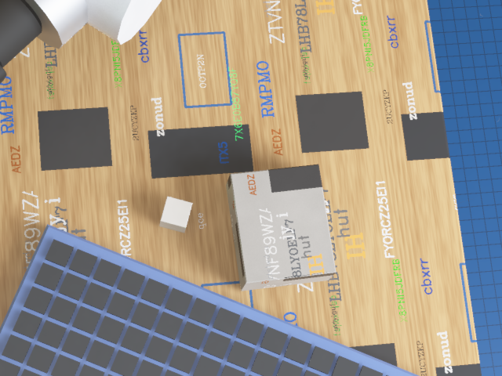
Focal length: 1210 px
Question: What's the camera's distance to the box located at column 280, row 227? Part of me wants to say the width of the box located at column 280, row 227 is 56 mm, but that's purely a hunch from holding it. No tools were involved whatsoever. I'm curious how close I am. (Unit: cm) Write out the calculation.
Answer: True size: about 7.1 cm
Opposite edges: (233, 233), (327, 220)
Apparent size = sqrt((327 - 233)^2 + (233 - 220)^2) = 95 px
Distance = focal length * true size / apparent size = 1210 * 7.1 / 95 = 90.4 cm
